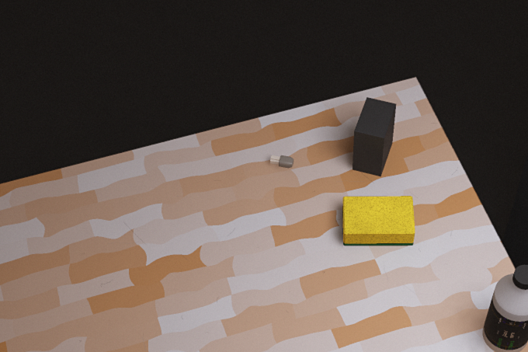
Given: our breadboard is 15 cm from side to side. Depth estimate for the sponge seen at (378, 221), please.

147 cm

